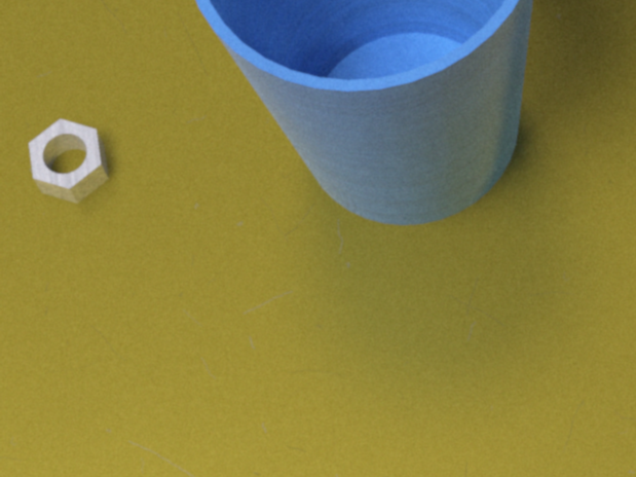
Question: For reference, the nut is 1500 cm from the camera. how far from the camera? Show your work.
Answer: 1500 cm can't be right, so I'll go by the picture.
Actual size ≈ 2.1 cm
Edge pixels: (38, 184), (99, 137)
Size in the image = sqrt((99 - 38)^2 + (184 - 137)^2) = 77 px
Focal length ≈ 2520 px
Distance from the camera = focal length * actual size / size in the image = 2520 * 2.1 / 77 = 68.7 cm
